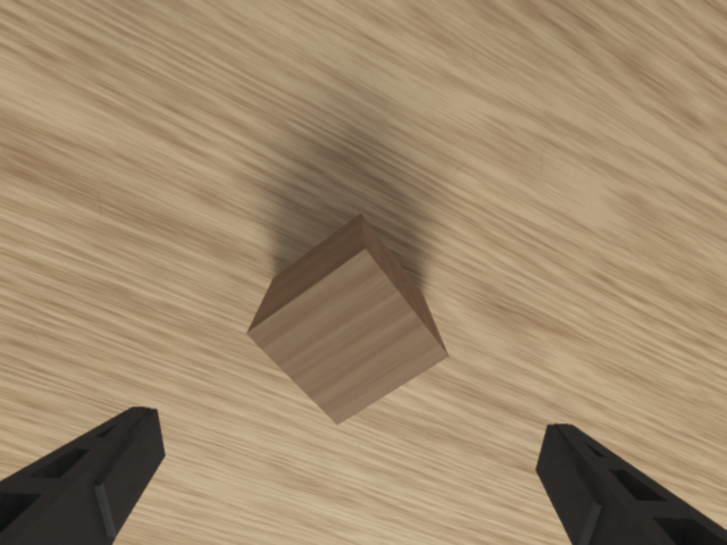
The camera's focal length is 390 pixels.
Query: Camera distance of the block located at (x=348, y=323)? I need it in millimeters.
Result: 127
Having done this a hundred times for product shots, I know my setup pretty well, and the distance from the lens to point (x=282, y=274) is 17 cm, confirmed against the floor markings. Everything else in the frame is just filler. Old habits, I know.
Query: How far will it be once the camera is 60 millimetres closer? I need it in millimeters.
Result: 110
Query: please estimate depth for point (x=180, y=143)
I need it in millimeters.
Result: 154
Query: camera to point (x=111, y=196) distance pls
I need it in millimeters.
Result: 161
